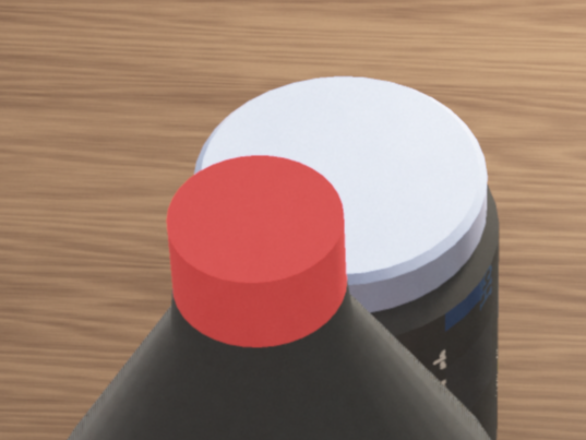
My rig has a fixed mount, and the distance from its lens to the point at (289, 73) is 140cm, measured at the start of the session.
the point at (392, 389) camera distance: 77.9cm
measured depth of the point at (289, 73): 140cm
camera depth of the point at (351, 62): 140.3cm
